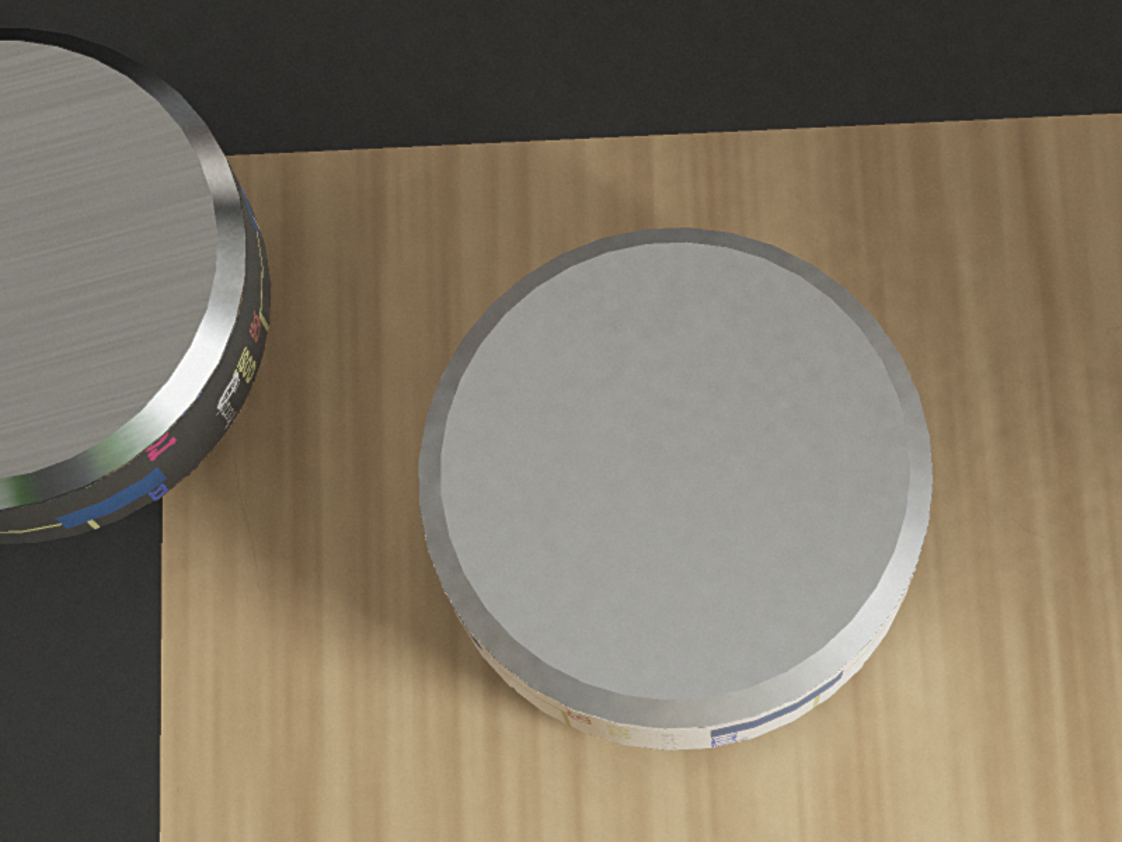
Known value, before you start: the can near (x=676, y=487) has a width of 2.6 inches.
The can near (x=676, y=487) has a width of 2.6 inches.
